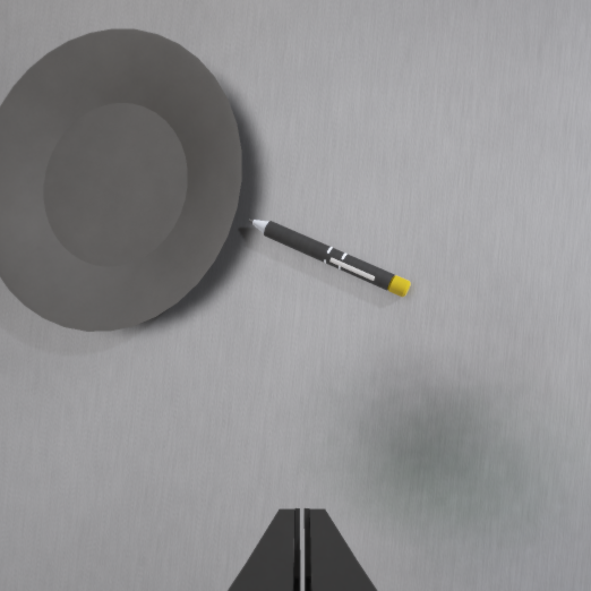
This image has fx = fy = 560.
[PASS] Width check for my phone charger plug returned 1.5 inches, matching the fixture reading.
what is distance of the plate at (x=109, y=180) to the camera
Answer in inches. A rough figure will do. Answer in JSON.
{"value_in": 12}

